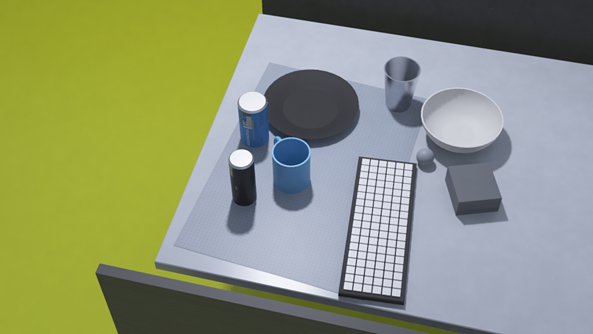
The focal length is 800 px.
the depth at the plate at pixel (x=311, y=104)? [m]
1.92

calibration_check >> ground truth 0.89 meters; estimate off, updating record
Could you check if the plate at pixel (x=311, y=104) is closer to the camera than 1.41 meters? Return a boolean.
true

